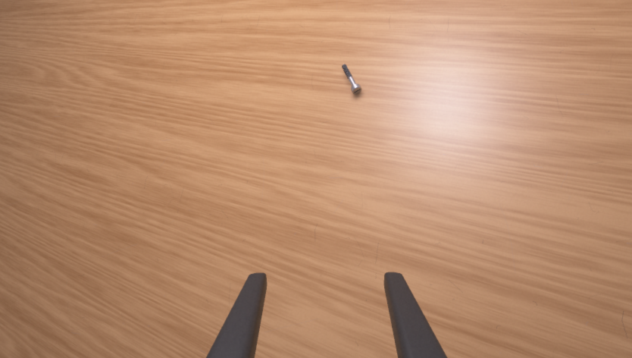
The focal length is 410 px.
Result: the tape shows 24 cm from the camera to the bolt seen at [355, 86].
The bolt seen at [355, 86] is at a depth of 24 cm.
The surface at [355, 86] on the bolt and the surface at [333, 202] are 7 cm apart.
